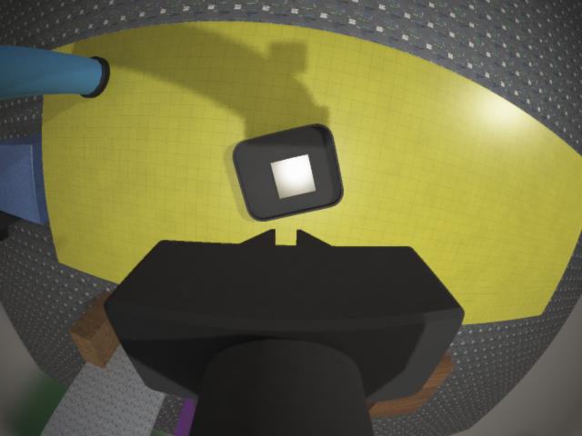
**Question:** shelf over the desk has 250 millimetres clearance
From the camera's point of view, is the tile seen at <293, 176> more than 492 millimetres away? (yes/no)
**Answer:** No

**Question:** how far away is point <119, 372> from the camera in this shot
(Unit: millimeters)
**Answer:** About 1301 millimetres

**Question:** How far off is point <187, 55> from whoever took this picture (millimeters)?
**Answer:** About 356 millimetres

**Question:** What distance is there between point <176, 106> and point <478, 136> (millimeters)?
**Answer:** About 587 millimetres

